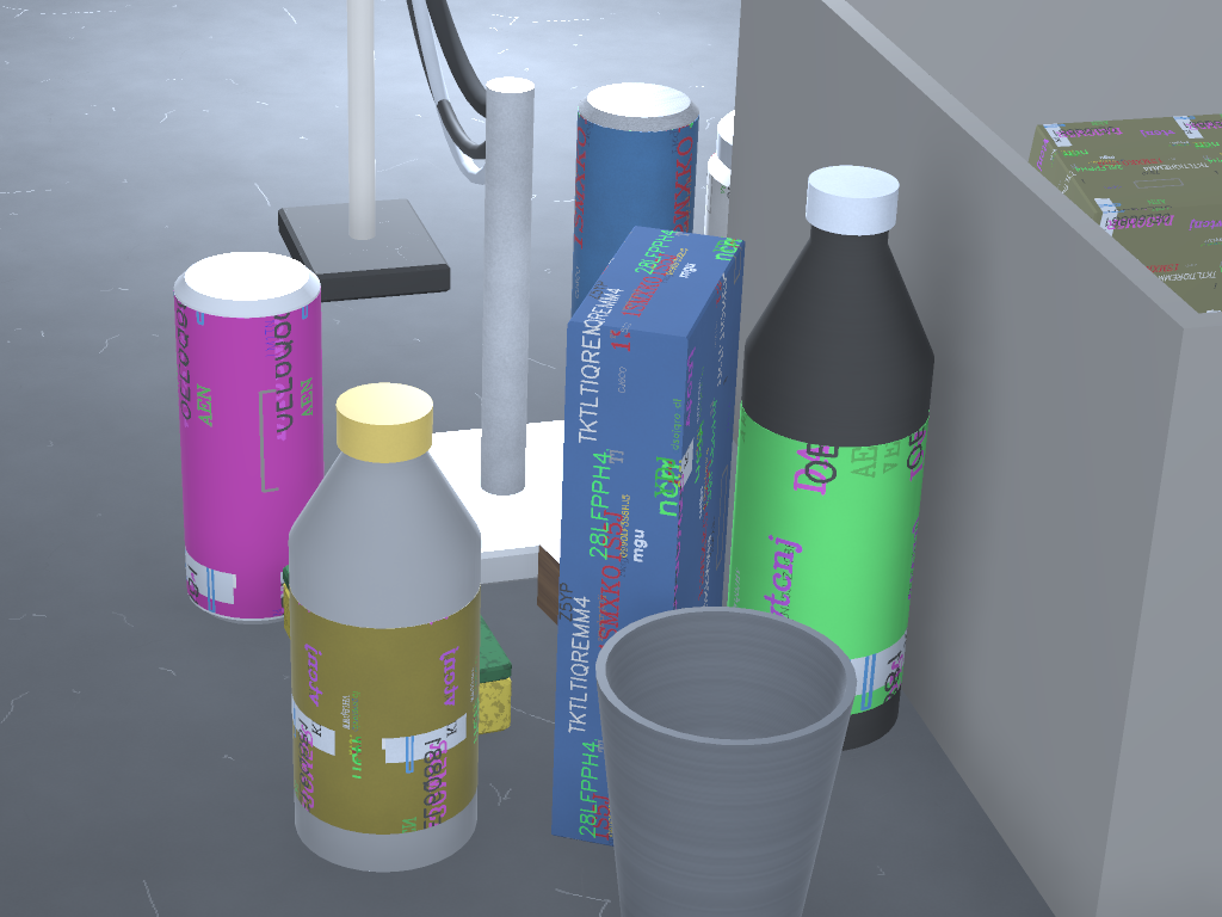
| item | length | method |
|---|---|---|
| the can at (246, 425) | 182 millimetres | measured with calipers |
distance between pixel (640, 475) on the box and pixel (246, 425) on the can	261 millimetres
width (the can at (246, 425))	68 millimetres
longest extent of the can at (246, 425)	182 millimetres
